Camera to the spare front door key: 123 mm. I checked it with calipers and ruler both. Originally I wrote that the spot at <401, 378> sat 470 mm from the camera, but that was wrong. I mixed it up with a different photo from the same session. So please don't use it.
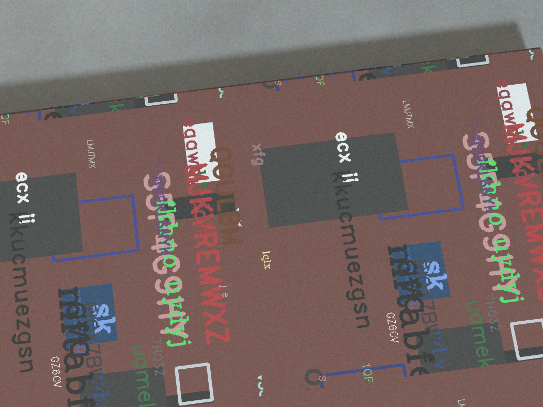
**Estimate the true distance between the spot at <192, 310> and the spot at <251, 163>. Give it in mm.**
44

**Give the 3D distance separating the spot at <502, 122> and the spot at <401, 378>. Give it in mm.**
77

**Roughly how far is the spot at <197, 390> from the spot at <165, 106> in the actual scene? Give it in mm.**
80

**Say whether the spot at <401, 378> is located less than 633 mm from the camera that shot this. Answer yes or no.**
yes

